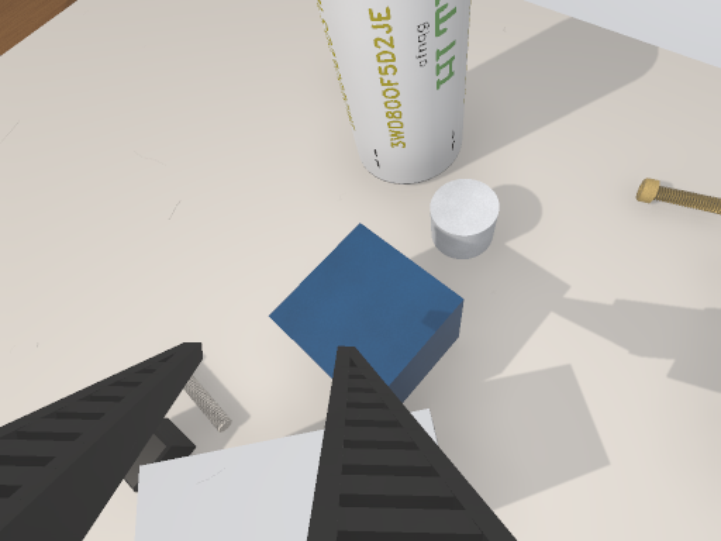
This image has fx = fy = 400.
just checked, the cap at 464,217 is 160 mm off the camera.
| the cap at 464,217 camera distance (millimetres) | 160 |
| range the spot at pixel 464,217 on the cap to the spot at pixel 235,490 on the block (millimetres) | 121 |
